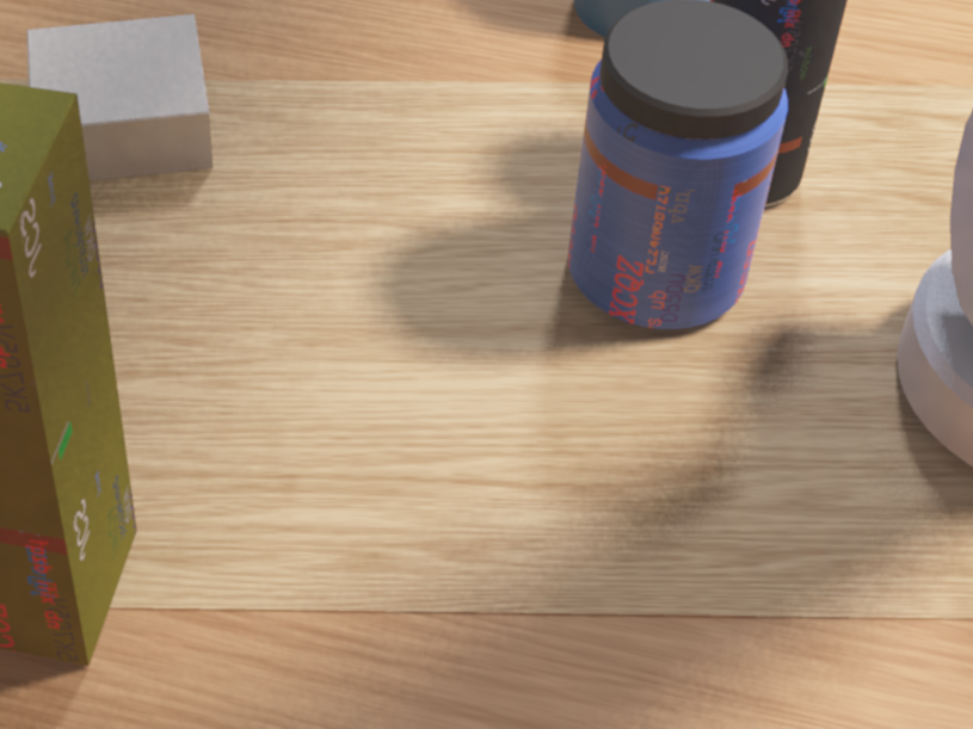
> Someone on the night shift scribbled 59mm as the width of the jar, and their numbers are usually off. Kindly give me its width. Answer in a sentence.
It's about 71mm across.
